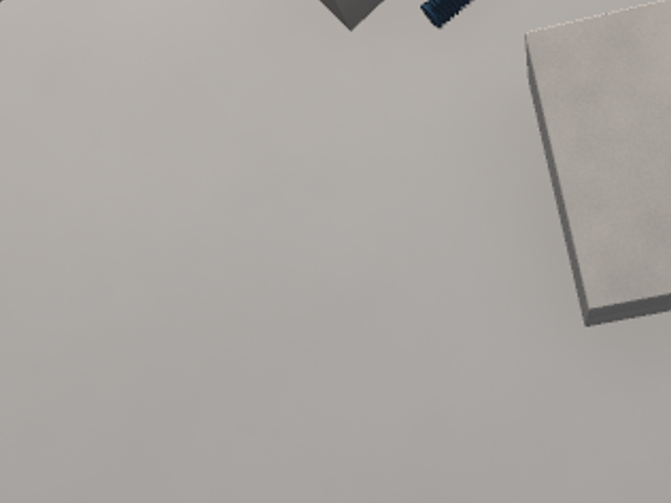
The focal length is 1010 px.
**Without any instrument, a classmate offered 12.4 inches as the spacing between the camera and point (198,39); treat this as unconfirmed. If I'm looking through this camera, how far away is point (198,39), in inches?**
15.8 inches.

